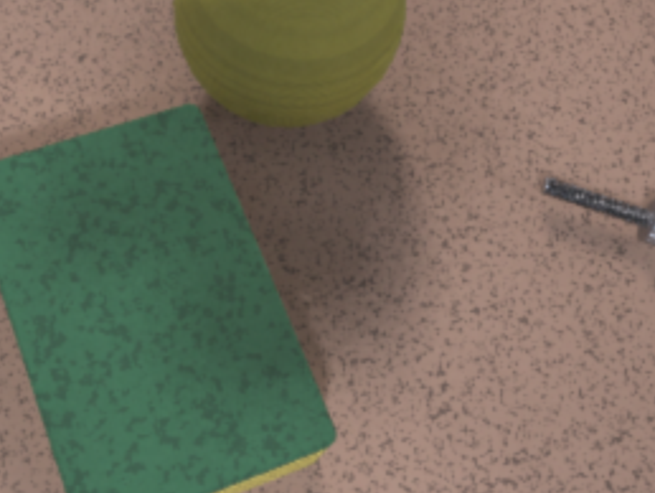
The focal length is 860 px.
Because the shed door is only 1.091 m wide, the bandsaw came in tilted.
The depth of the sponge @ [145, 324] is 0.208 m.
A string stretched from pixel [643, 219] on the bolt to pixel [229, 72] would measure 0.135 m.
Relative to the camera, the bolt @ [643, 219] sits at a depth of 0.273 m.
